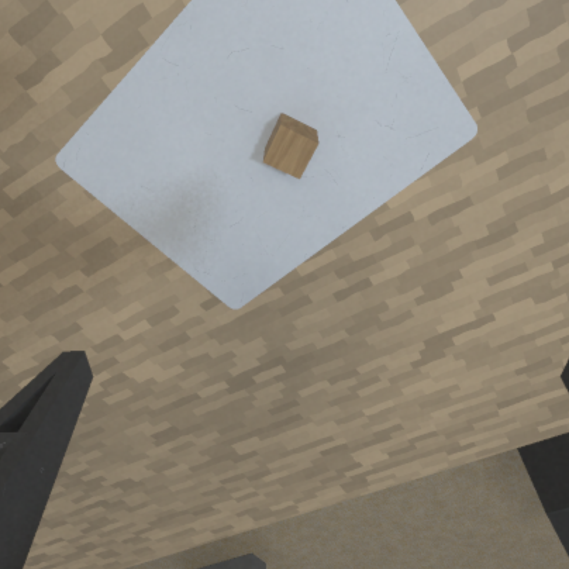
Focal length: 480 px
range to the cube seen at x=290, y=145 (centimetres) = 37.9
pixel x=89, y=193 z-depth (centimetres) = 44.4
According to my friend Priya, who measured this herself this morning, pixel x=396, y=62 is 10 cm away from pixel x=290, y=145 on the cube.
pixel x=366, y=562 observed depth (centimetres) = 218.3
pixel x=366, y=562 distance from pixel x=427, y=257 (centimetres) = 217.4
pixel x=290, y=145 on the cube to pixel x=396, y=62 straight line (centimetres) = 10
